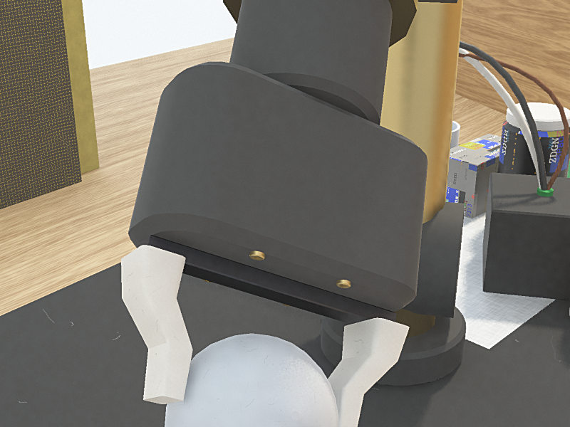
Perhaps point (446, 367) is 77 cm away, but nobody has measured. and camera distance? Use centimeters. Around 71.8 cm.
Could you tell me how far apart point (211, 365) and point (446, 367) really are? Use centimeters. Around 50.6 cm.
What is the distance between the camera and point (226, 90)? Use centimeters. Around 26.5 cm.
